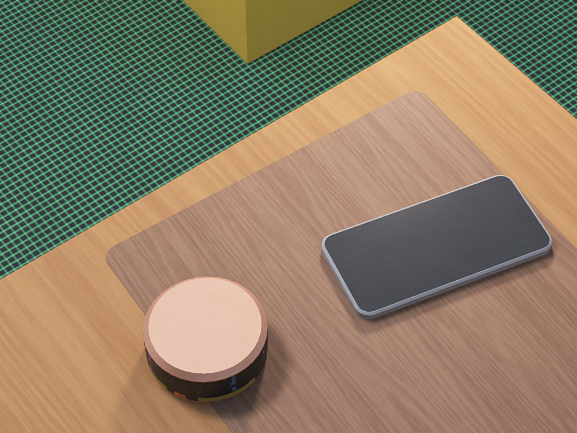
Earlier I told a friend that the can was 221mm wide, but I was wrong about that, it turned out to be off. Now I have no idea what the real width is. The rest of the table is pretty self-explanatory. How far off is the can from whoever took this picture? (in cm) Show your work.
Physical size ~ 8.4 cm
Opposite edges: (143, 339), (267, 339)
Apparent size = 267 - 143 = 124 px
Focal length ~ 1450 px
Distance = focal length * physical size / apparent size = 1450 * 8.4 / 124 = 98.2 cm
